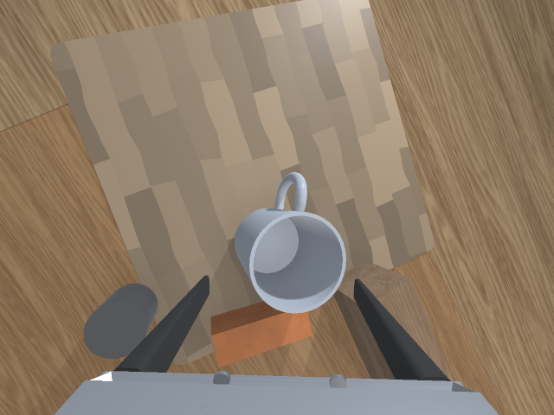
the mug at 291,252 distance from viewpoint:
32.3 cm
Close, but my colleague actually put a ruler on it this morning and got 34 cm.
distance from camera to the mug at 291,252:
34 cm
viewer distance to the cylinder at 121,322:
24.5 cm
